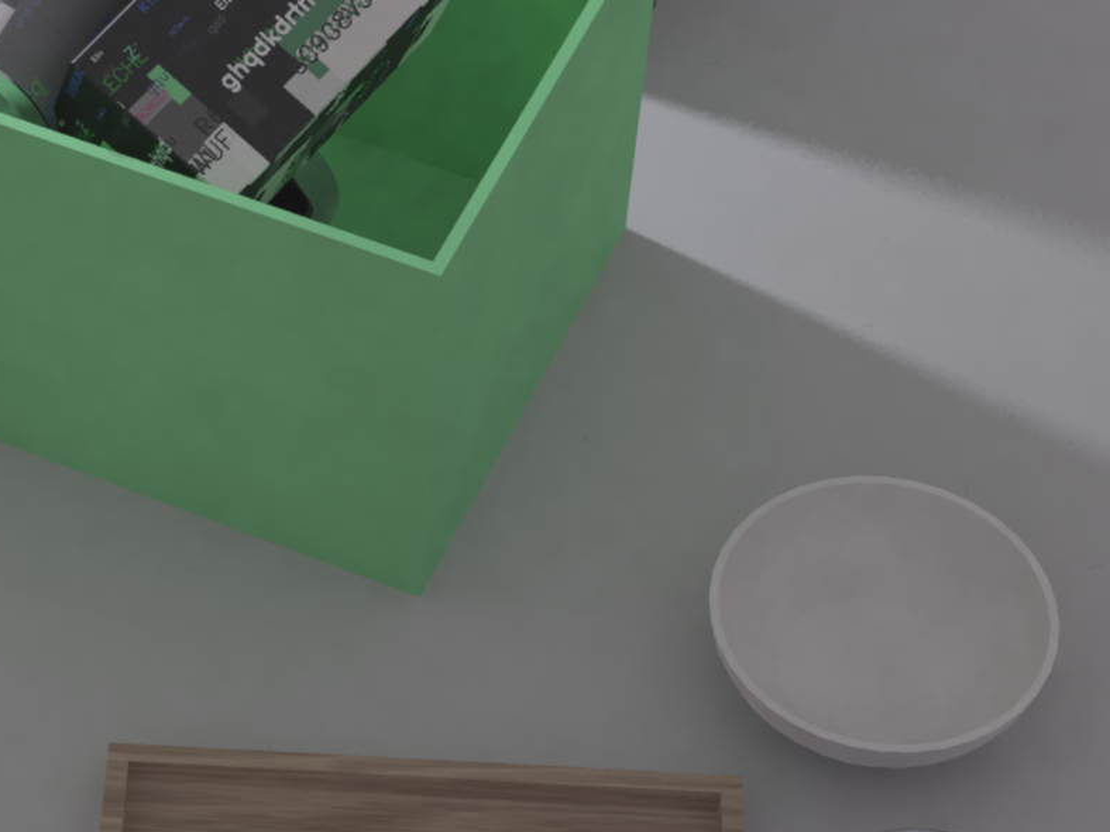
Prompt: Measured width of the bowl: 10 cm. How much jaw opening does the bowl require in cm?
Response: 10 cm

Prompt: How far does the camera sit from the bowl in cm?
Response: 112 cm

